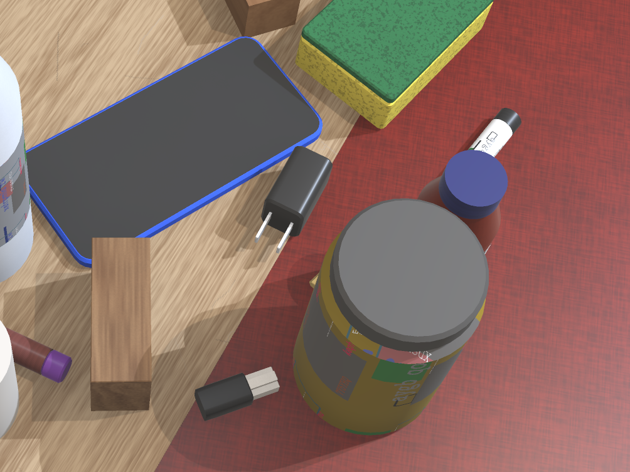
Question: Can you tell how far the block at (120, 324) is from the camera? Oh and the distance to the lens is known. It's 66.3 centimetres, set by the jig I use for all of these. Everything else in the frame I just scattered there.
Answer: 66.3 centimetres

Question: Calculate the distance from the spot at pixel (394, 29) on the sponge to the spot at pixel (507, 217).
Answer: around 12.3 centimetres

